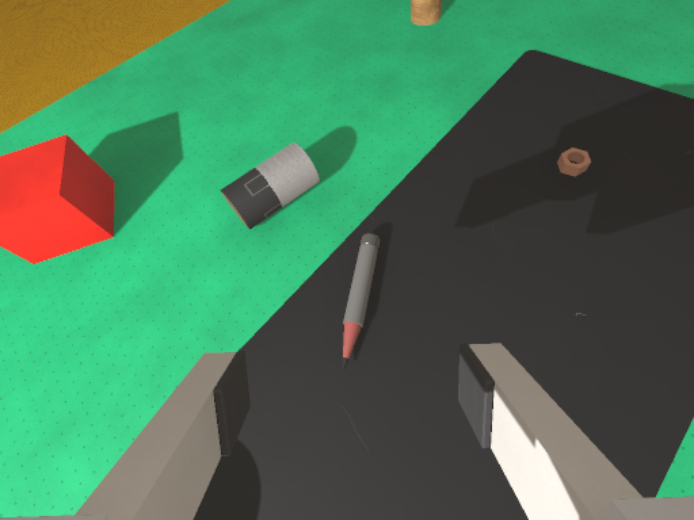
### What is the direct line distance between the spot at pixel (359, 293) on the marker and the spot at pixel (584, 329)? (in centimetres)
12.4 cm

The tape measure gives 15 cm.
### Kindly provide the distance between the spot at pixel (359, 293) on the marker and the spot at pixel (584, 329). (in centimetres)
15 cm

